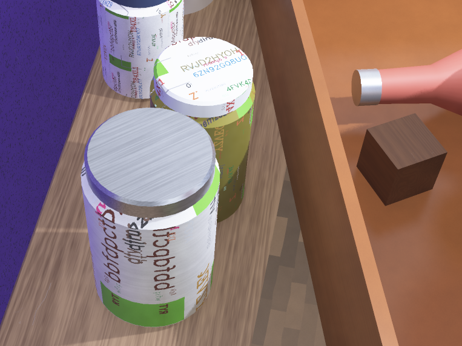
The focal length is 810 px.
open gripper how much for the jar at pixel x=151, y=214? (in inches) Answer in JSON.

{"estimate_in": 3.2}

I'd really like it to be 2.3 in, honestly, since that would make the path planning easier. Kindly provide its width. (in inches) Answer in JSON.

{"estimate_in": 3.2}

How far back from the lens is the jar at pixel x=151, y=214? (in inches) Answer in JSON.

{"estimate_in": 18.6}

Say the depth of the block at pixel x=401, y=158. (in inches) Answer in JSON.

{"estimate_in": 24.4}

